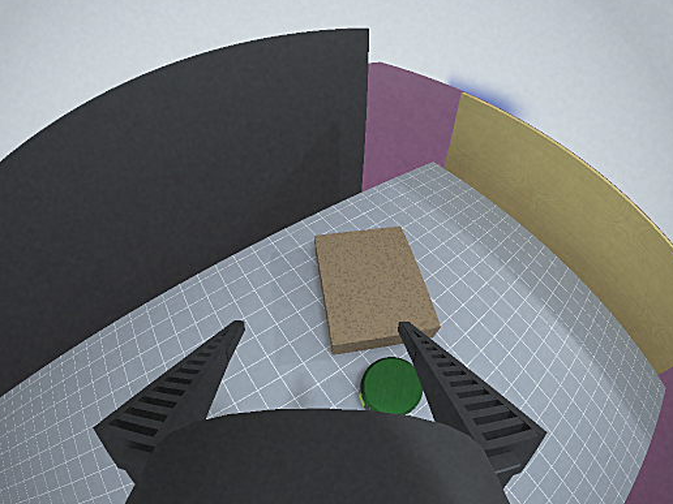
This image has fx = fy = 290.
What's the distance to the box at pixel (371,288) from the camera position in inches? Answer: 17.3in
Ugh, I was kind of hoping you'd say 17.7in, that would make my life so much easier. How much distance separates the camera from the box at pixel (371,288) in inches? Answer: 17.3in
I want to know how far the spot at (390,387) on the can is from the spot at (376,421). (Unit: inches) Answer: 13.9in
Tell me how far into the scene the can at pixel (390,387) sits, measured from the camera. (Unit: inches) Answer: 13.5in
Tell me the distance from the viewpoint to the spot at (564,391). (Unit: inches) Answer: 13.8in
